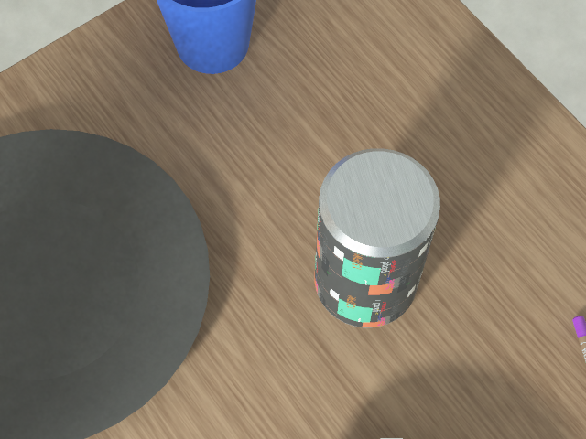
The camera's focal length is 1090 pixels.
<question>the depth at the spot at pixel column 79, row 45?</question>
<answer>Somewhere near 77.4 centimeters.</answer>
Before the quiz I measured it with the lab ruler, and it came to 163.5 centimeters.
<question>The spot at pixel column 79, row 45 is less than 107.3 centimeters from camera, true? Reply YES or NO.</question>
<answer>NO</answer>
